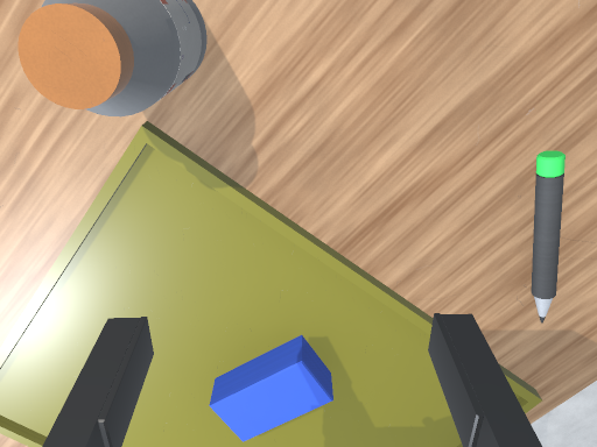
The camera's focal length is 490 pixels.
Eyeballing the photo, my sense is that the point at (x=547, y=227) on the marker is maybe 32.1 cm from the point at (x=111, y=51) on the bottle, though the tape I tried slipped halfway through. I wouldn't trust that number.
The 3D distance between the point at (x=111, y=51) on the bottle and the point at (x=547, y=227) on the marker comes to 23.1 cm.
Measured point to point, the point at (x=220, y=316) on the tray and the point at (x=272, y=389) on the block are 5.4 cm apart.
